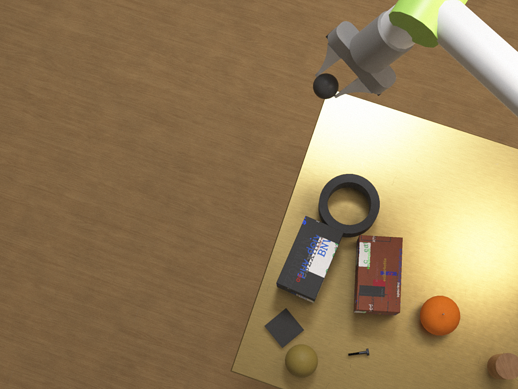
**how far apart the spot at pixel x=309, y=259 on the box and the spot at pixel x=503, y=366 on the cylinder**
About 0.36 m.

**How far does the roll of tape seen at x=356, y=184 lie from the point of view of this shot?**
About 1.64 m.

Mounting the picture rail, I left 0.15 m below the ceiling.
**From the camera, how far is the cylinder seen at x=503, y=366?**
About 1.54 m.

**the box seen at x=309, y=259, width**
About 0.07 m.

